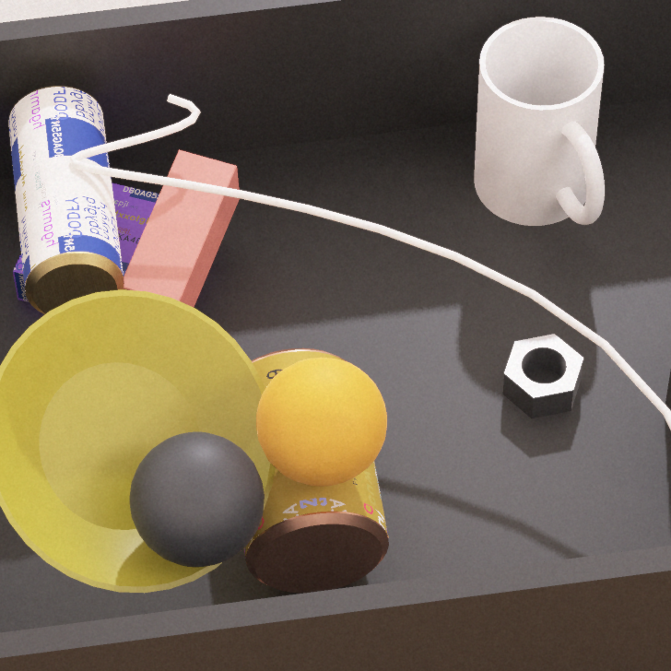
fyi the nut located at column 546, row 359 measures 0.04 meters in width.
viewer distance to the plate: 1.34 meters
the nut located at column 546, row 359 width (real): 0.04 meters
